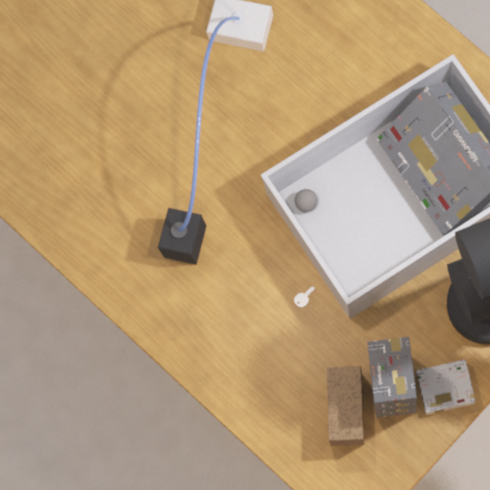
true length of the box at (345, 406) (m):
0.12
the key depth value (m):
2.66
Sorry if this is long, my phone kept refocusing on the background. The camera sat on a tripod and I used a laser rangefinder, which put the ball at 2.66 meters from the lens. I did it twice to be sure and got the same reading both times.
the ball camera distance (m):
2.66
